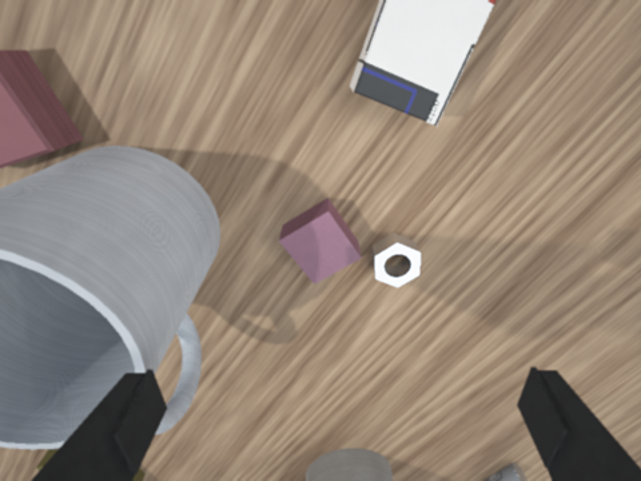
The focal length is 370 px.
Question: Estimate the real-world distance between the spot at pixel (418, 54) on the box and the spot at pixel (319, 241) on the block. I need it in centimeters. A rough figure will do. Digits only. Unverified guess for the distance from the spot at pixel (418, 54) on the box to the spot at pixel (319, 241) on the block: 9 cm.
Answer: 10

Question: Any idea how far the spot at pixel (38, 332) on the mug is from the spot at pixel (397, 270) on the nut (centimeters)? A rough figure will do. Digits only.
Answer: 18

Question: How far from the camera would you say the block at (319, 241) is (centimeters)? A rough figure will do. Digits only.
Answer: 19

